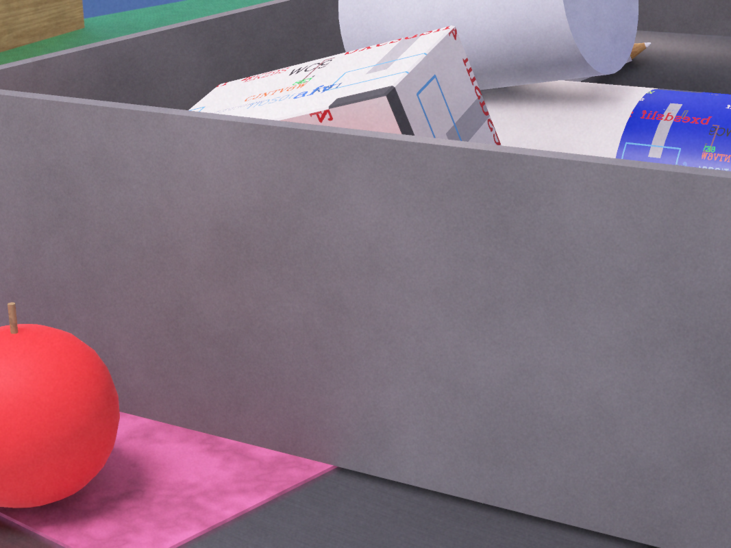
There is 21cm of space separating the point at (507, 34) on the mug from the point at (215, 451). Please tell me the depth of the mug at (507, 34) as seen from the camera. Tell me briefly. 60cm from the camera.
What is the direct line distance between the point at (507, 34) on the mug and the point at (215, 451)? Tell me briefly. It comes to 21cm.
